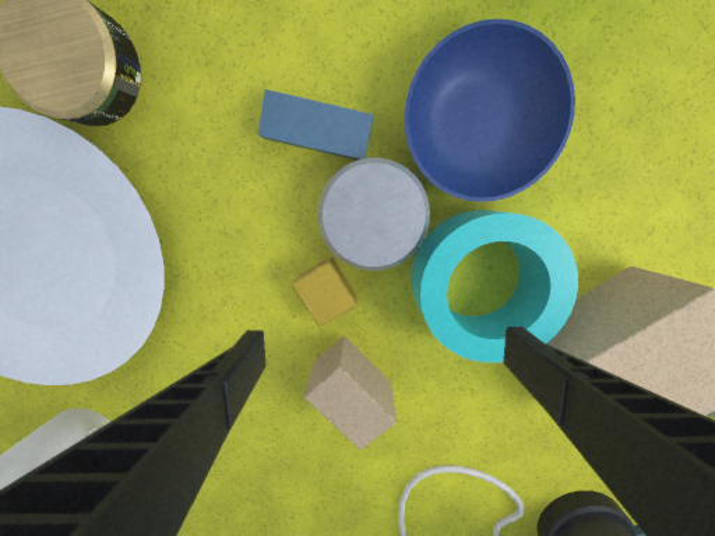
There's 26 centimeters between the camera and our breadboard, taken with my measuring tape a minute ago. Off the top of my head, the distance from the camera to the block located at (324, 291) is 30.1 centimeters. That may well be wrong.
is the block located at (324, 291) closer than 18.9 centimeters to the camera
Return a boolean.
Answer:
False
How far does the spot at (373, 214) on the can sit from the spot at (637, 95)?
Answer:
22.7 centimeters.
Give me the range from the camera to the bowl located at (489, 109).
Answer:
25 centimeters.
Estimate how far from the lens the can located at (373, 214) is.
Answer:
23.9 centimeters.
